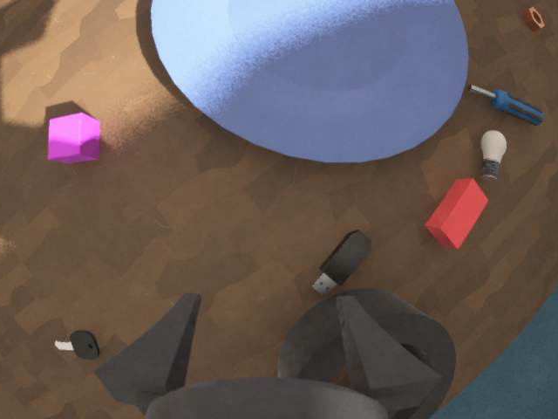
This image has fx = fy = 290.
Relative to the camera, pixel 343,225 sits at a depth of 0.186 m.
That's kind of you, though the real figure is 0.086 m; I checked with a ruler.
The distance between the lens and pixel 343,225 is 0.086 m.
